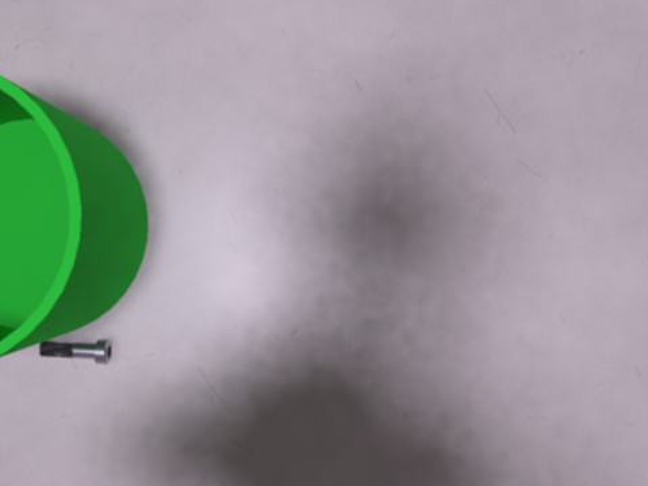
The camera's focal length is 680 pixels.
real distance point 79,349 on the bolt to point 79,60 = 10.9 cm.
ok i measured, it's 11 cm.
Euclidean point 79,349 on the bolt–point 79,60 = 11 cm.
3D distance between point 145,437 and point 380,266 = 11.2 cm.
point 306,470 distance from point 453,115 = 14.6 cm.
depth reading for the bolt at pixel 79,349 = 25 cm.
